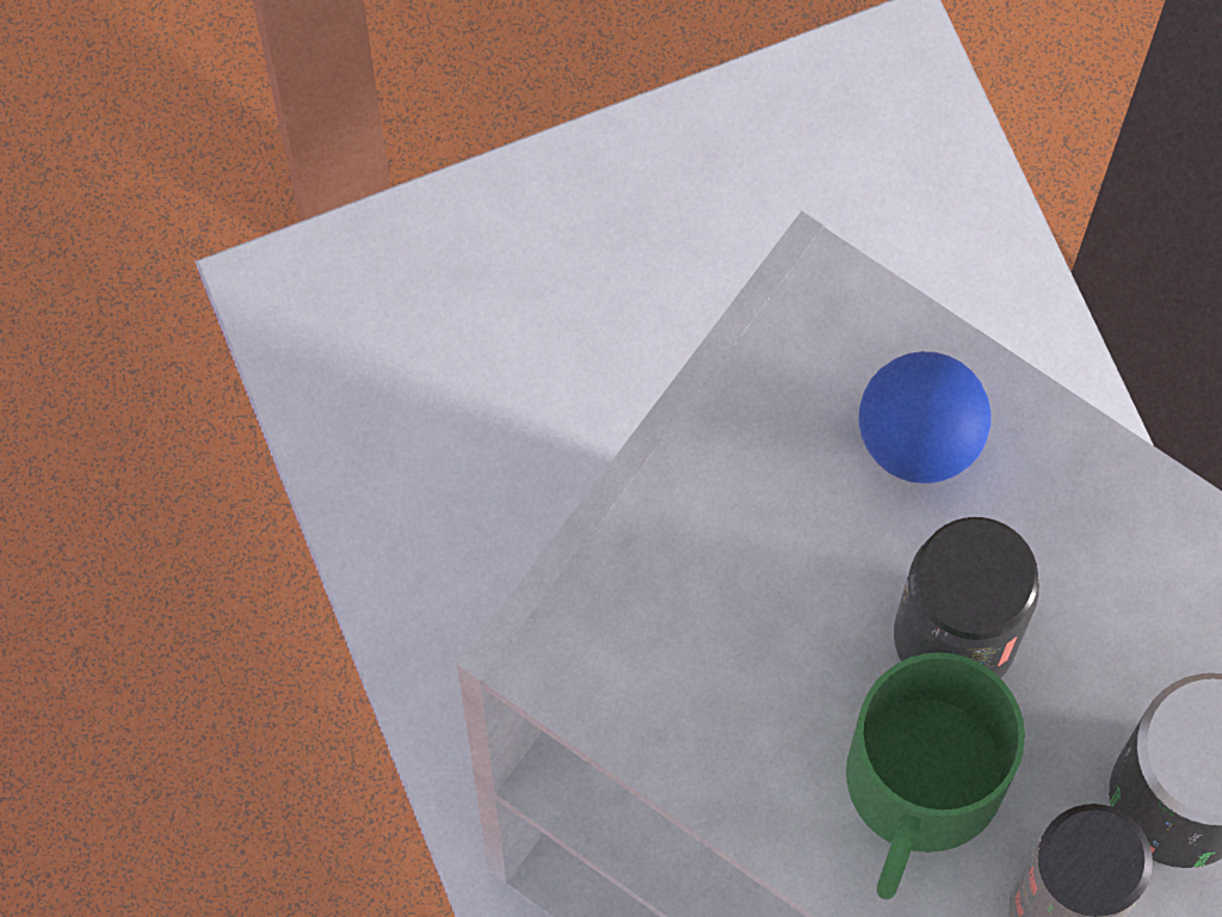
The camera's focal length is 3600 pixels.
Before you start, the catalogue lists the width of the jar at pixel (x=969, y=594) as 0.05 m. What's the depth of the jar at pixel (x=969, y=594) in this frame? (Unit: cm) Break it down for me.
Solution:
Actual span ≈ 5.0 cm (from the question)
Edges: (907, 580), (1032, 611)
Apparent span = sqrt((1032 - 907)^2 + (611 - 580)^2) = 129 px
Distance from the camera = focal length * actual span / apparent span = 3600 * 5.0 / 129 = 139.5 cm
